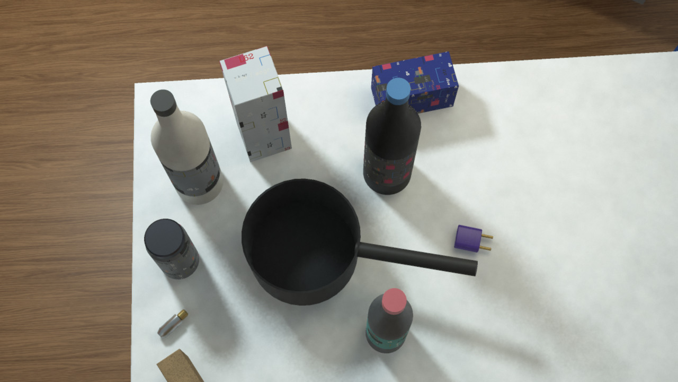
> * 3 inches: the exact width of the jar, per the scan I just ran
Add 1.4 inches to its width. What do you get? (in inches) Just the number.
4.4
